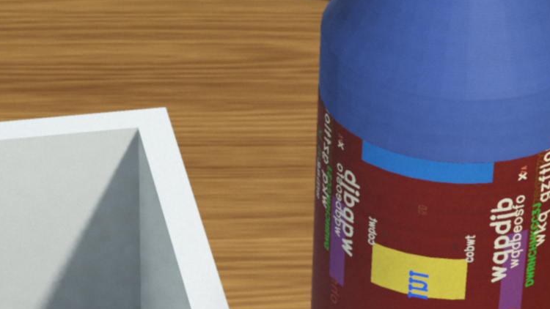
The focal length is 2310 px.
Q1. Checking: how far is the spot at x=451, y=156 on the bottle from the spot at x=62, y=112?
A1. 186.5 cm

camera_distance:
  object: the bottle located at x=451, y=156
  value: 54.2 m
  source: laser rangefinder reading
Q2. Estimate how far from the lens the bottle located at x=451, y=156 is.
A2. About 54.2 cm, going by the photo. Is 54.2 m a typo?

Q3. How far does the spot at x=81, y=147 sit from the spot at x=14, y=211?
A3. 2.6 cm

